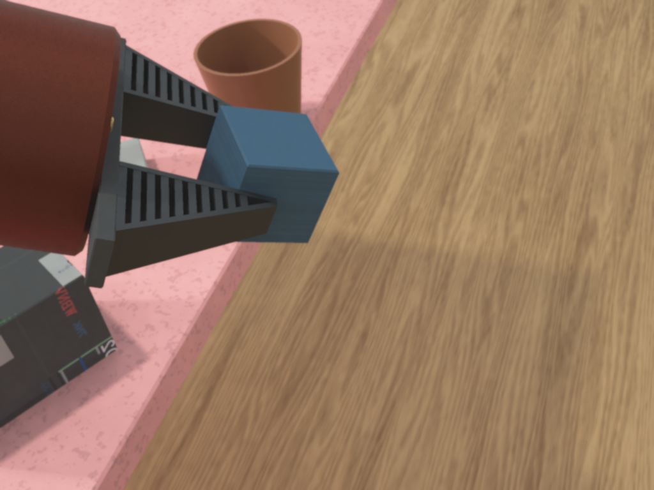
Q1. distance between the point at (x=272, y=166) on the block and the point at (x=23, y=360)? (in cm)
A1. About 28 cm

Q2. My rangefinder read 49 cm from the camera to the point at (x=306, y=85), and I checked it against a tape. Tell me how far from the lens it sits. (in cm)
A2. 49 cm

